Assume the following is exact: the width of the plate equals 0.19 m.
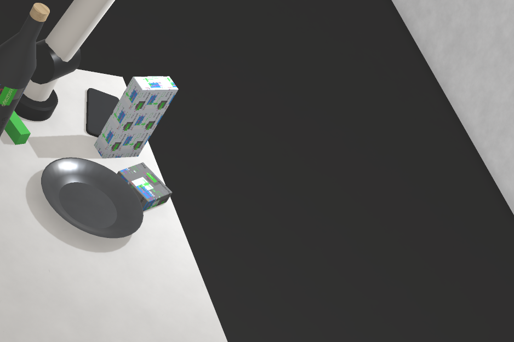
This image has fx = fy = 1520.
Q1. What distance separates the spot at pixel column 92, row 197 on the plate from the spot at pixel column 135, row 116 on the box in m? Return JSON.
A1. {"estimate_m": 0.17}

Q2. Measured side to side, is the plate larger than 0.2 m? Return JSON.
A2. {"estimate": false}

